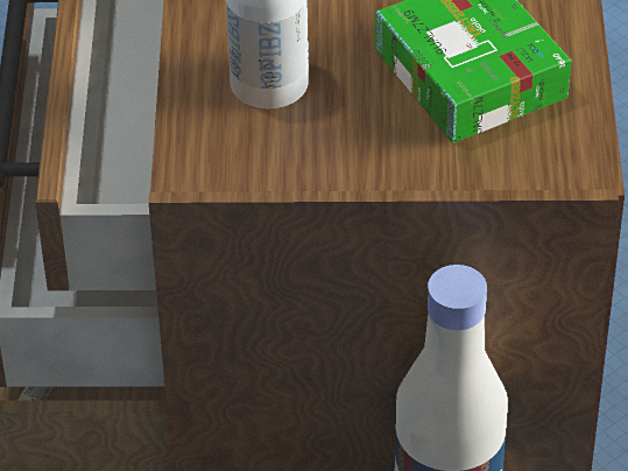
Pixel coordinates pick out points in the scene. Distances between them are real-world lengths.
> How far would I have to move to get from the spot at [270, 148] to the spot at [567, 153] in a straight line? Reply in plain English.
Close to 0.16 m.
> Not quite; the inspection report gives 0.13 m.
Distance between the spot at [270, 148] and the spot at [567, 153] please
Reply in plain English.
Based on your figure, 0.13 m.
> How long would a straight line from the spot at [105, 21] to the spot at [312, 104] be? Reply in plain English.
0.17 m
